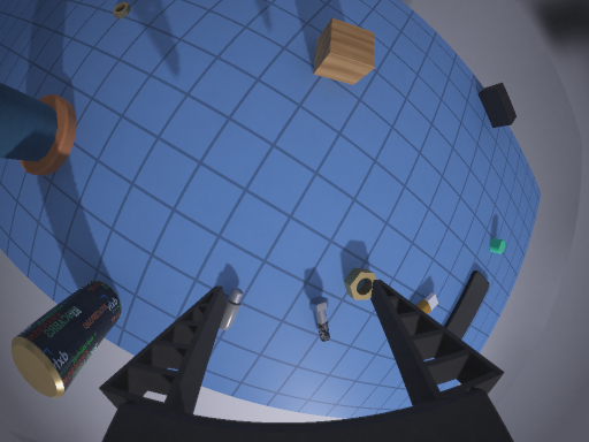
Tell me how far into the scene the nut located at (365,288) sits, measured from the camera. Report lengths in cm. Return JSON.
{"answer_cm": 26.6}

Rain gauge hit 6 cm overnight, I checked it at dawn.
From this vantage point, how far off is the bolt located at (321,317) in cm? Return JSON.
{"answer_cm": 24.7}

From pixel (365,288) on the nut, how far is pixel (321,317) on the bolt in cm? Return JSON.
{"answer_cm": 6.1}

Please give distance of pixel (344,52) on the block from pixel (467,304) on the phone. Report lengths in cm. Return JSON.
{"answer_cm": 41.1}

